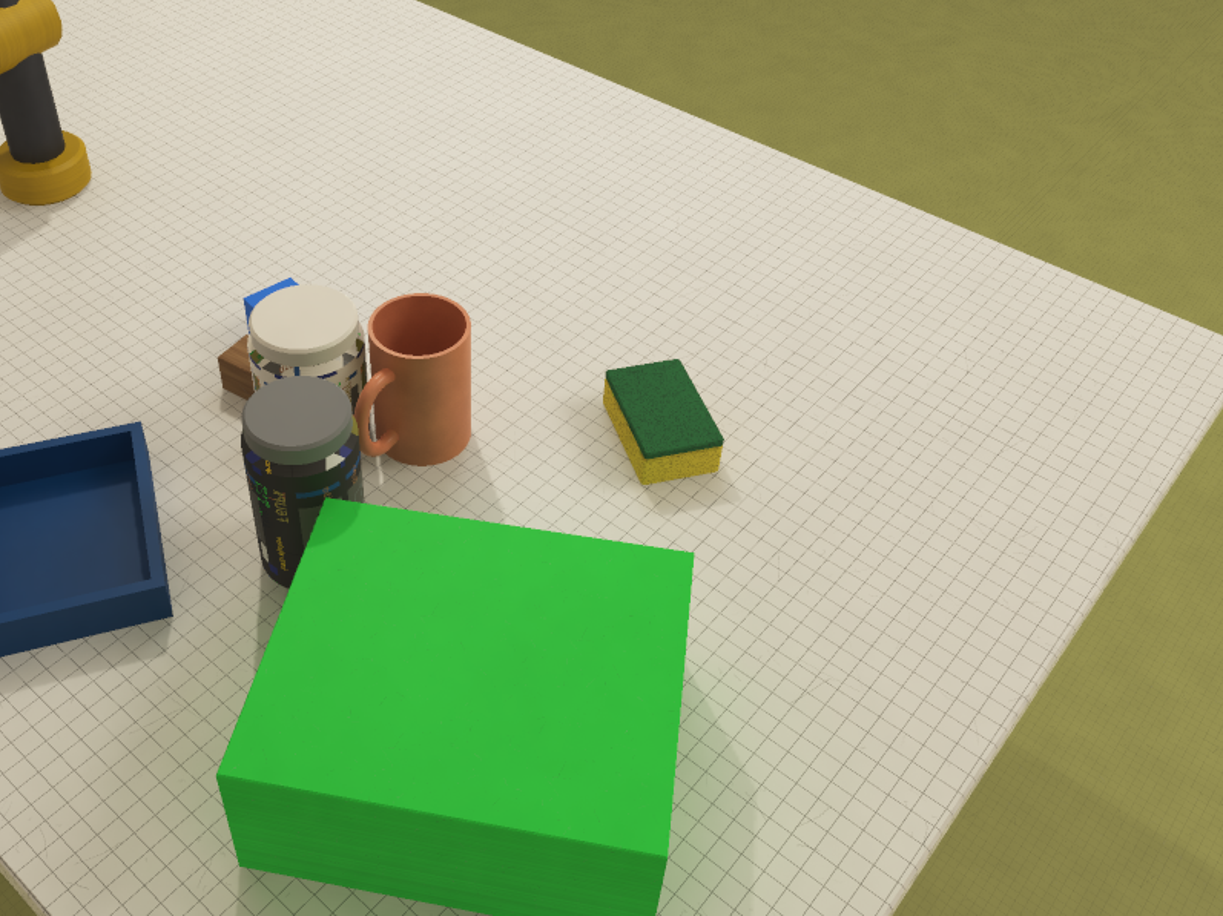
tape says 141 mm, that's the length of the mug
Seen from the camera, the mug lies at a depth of 978 mm.
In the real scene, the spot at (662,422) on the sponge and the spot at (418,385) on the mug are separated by 206 mm, point to point.
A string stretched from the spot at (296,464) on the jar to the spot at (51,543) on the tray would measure 255 mm.
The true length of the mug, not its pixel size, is 141 mm.
